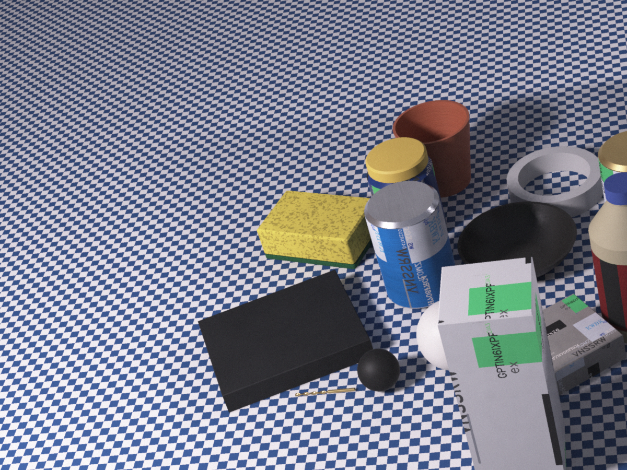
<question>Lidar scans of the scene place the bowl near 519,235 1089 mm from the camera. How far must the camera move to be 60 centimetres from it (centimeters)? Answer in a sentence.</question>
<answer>That would be 48.9 centimetres.</answer>
